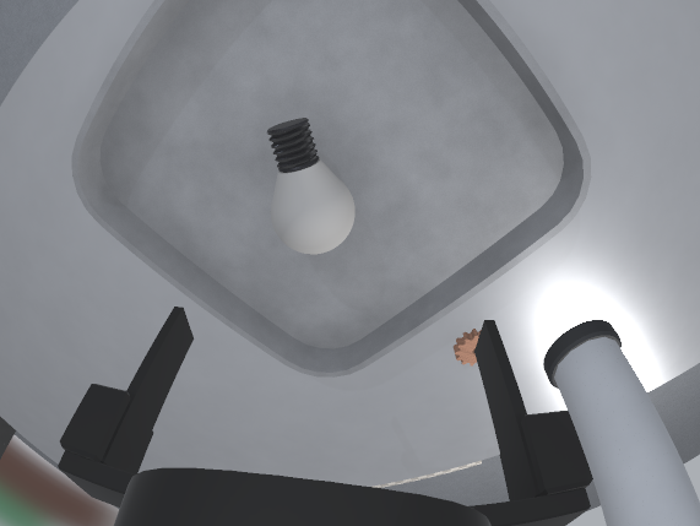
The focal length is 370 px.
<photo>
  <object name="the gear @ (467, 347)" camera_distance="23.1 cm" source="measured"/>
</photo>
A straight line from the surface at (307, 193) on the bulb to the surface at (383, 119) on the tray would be 5.2 cm long.
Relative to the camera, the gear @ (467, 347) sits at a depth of 23.1 cm.
